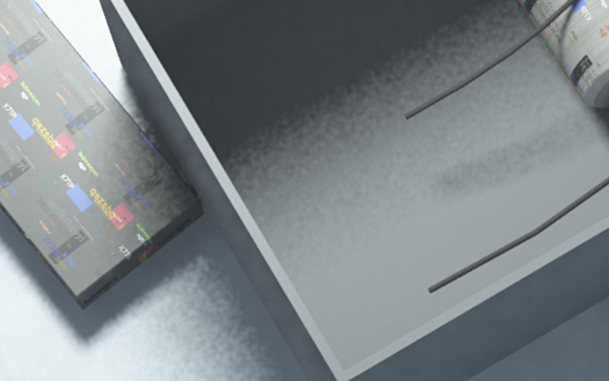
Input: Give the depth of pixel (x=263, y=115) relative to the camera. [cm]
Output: Approximately 184 centimetres.
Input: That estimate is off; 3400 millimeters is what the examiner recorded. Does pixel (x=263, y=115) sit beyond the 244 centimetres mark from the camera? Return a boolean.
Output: True
